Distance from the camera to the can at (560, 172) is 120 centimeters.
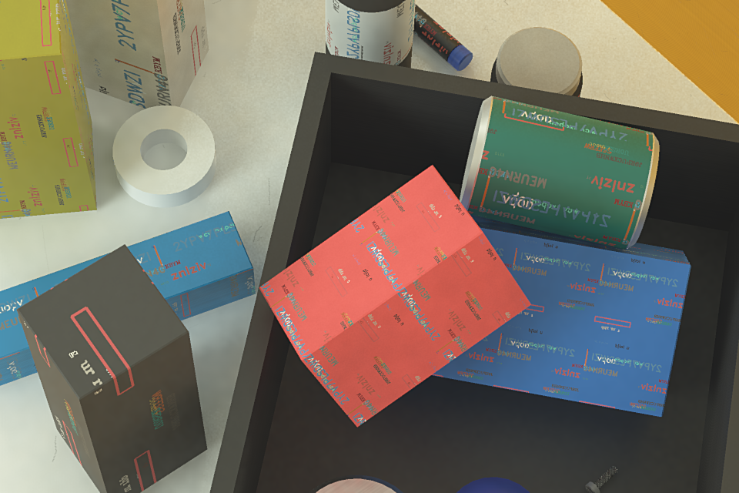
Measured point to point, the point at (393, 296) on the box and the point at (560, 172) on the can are 14.2 centimeters apart.
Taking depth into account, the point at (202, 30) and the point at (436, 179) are 28.3 centimeters apart.
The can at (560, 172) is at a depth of 120 centimeters.
